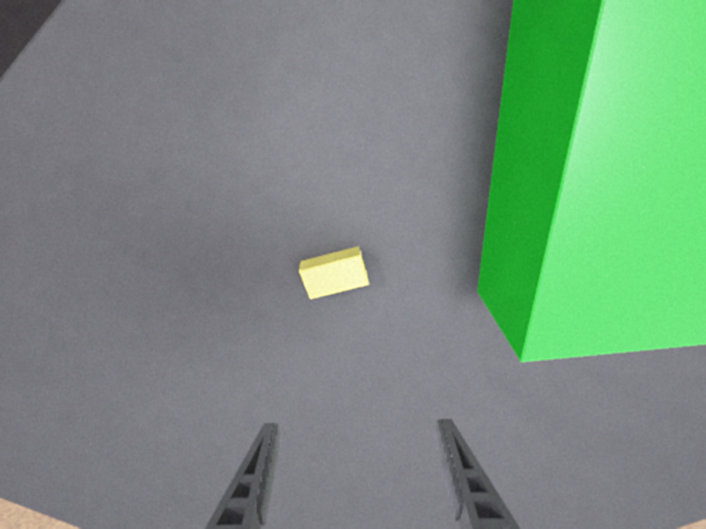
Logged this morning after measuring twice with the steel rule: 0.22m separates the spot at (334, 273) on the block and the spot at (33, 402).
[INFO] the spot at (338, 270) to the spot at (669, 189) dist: 0.132m.
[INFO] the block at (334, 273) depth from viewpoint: 0.182m.
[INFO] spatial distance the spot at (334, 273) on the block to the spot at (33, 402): 0.22m.
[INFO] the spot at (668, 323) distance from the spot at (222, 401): 0.248m.
